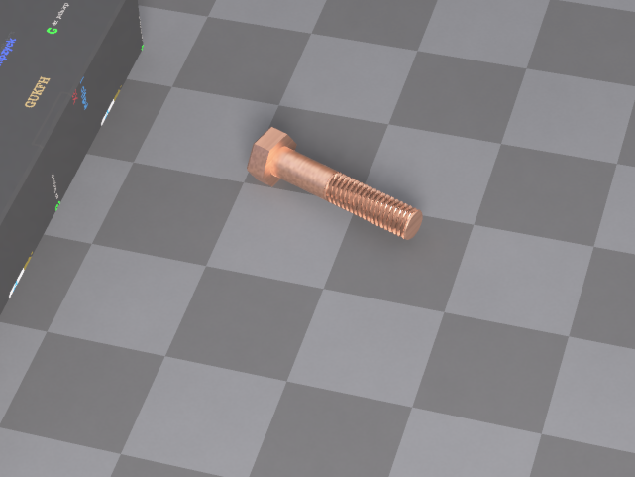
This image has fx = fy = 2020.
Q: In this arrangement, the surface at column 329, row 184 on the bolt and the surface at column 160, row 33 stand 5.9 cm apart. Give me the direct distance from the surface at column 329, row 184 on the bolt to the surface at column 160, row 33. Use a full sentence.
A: The Euclidean distance from the surface at column 329, row 184 on the bolt to the surface at column 160, row 33 measures 5.9 cm.
